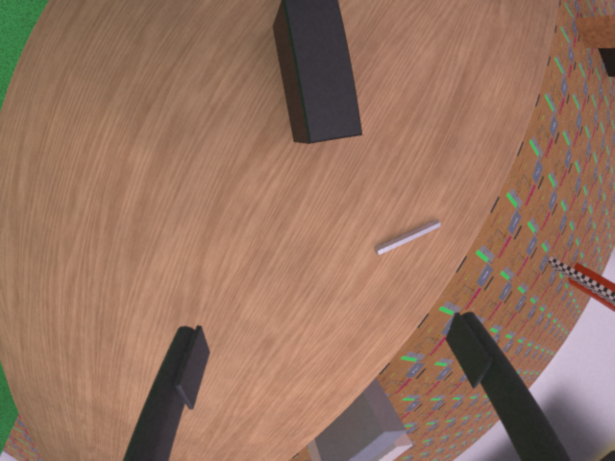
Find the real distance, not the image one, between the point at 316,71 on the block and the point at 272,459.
Approximately 21.5 inches
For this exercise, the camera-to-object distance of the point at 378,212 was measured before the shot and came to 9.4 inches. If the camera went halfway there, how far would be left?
4.7 inches
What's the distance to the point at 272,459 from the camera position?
Approximately 14.1 inches
